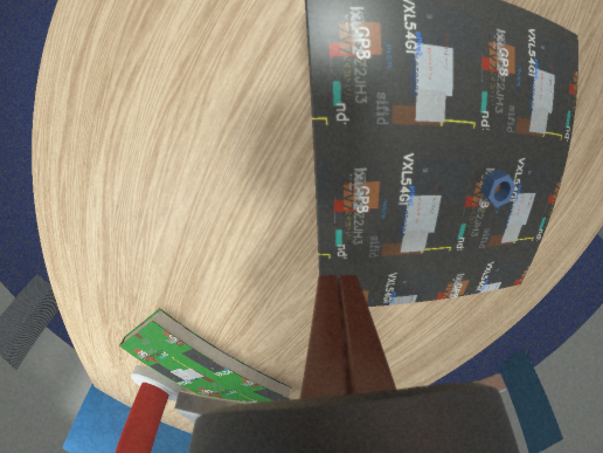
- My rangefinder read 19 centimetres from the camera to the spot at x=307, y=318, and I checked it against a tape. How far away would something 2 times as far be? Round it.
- 38 centimetres
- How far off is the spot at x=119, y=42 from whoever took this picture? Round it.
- approx. 9 centimetres
